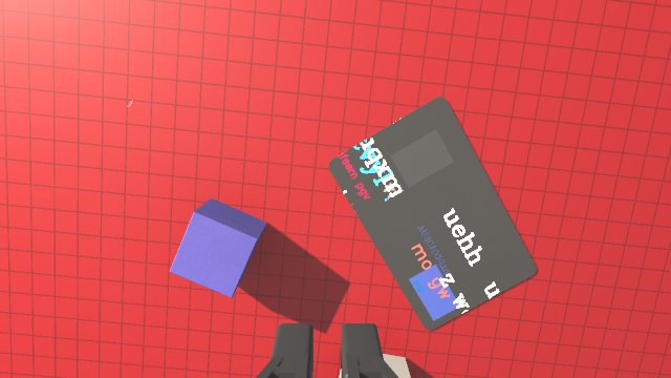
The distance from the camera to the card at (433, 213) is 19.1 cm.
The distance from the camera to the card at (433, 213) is 19.1 cm.
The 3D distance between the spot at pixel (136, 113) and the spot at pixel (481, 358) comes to 17.9 cm.
